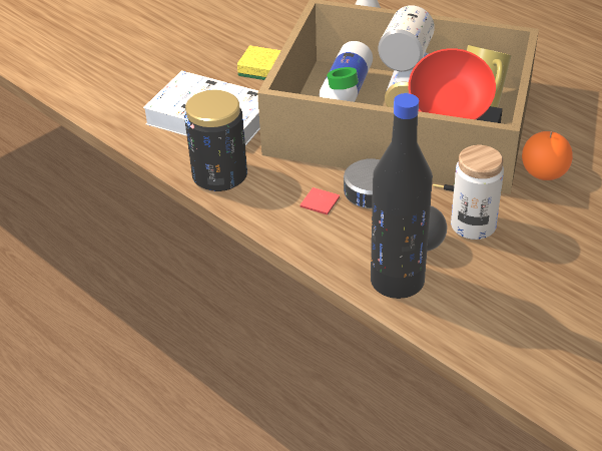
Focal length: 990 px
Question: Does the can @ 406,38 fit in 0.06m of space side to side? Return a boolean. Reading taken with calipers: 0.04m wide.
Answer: True

